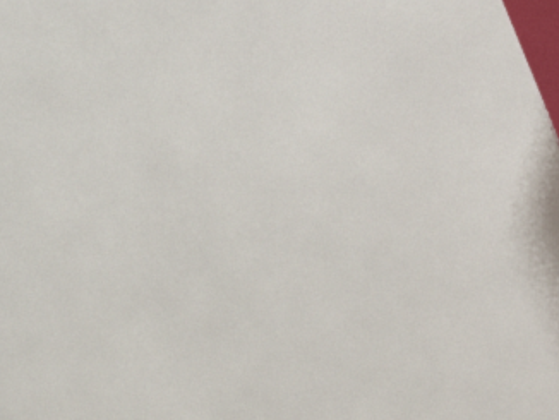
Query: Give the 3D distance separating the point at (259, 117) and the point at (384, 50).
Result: 5.3 cm.
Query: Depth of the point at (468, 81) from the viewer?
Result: 28.8 cm.
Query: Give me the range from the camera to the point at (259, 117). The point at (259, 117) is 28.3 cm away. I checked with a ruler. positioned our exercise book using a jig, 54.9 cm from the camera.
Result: 28.3 cm.
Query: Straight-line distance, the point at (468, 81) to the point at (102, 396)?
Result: 19.6 cm.
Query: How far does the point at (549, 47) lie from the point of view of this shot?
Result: 73.9 cm.
